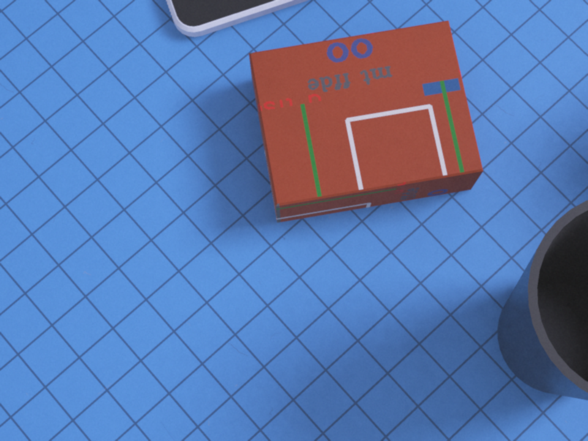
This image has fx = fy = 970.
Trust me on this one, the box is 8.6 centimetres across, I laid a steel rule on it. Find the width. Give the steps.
Physical span ~ 8.6 cm (as stated)
Answer: 8.6 cm
